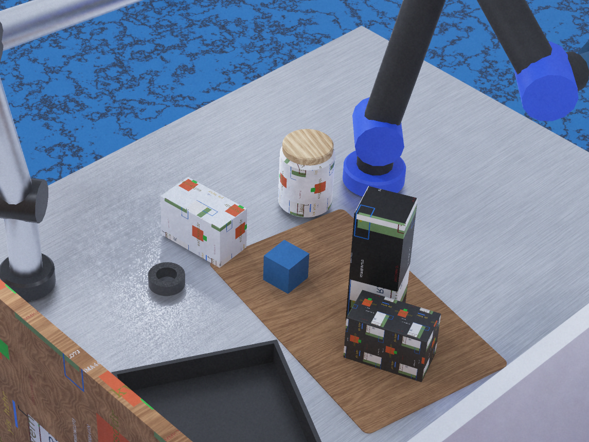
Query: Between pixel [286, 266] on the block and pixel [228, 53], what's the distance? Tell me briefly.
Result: Estimated: 225 cm.
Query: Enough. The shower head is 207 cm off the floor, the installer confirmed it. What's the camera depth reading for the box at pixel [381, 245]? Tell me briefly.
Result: 205 cm or so.
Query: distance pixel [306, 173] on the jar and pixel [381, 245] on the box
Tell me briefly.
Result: Around 28 cm.
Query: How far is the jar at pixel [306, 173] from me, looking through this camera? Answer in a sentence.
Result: I'd say 228 cm.
